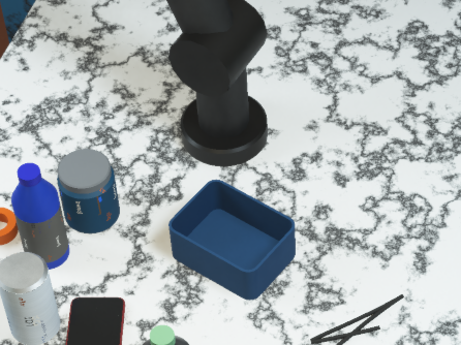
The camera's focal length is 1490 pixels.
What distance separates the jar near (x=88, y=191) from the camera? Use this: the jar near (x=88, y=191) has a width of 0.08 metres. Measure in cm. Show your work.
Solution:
Real span ≈ 8.0 cm (given)
Edge pixels: (60, 196), (115, 185)
Apparent span = √((115 − 60)² + (196 − 185)²) = 56 px
Distance from the camera = focal length × real span ÷ apparent span = 1490 × 8.0 ÷ 56 = 212.9 cm
